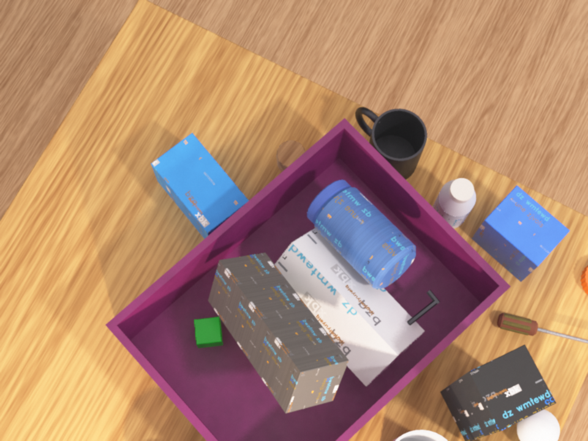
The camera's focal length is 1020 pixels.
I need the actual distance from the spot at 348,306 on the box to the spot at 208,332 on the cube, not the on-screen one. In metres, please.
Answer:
0.19 m.
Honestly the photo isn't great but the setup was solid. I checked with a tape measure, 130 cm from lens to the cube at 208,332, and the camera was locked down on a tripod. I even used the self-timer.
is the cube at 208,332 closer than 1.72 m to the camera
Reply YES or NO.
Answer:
YES.
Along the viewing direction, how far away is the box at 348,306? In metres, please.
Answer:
1.25 m.
